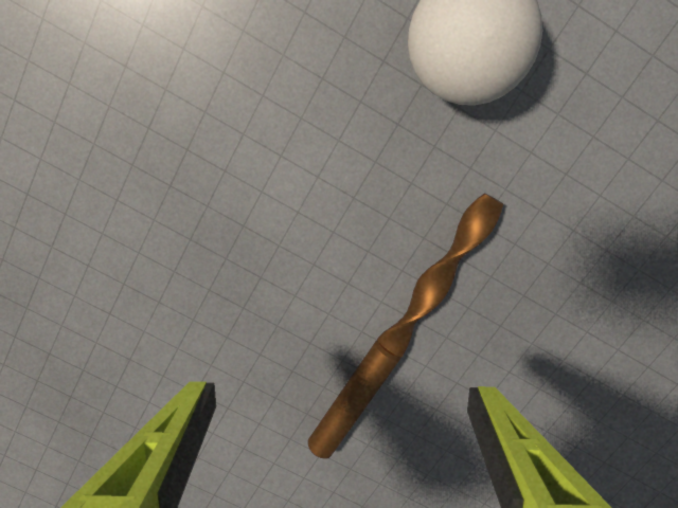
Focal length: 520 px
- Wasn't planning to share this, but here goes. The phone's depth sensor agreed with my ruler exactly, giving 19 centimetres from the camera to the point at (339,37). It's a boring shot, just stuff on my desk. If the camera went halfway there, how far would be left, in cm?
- 9.5 centimetres
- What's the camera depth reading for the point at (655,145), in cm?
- 19.8 centimetres
